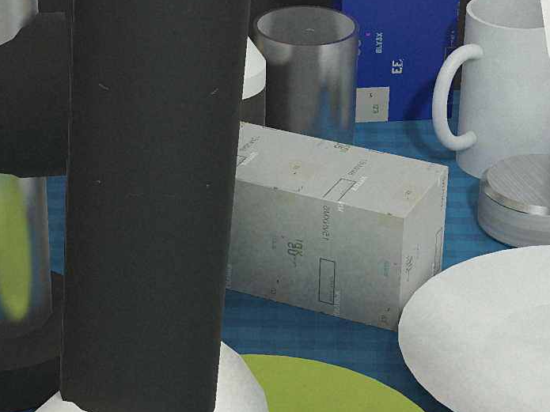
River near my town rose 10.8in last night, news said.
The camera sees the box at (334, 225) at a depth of 42in.
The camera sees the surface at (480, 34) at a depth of 48in.
